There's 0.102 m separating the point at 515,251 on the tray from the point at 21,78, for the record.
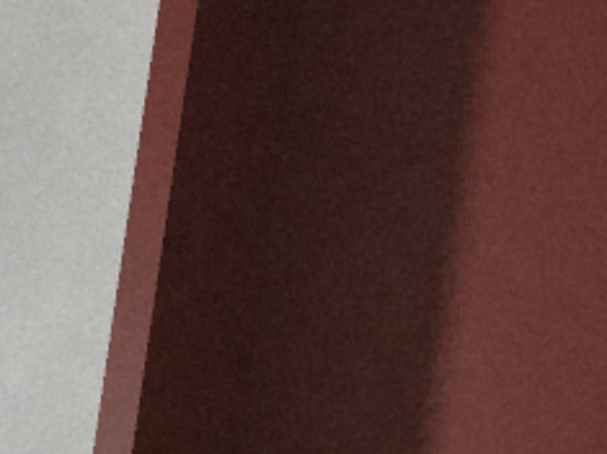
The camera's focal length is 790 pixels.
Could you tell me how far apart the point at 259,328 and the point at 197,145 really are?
0.036 m
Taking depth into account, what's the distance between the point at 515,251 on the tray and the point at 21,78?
0.102 m
